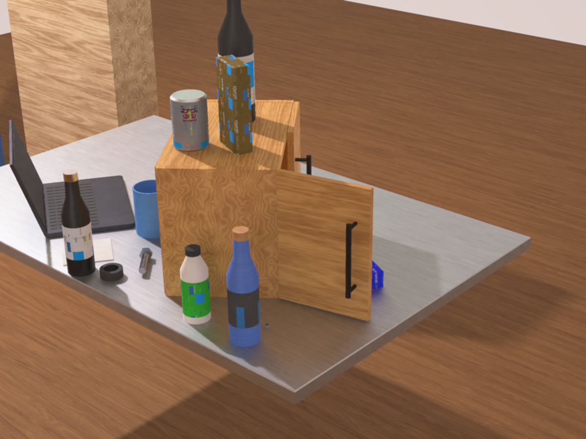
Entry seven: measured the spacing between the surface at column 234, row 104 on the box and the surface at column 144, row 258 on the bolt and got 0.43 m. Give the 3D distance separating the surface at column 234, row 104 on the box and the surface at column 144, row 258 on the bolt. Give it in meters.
From what you told me, 0.43 m.

